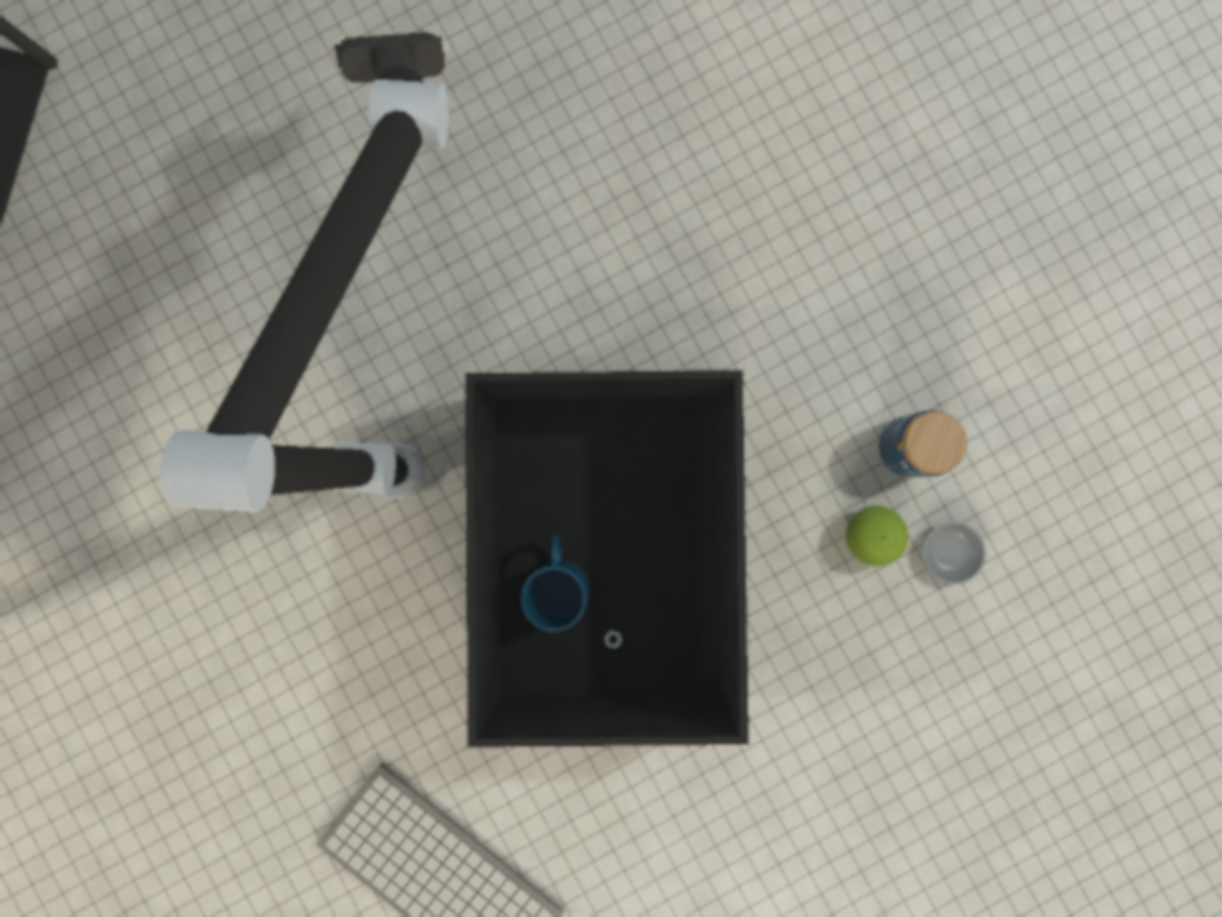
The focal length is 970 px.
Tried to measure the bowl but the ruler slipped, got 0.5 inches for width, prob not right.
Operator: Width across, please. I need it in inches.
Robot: 3
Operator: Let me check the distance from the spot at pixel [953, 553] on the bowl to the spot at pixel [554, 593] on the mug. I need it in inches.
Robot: 20.3
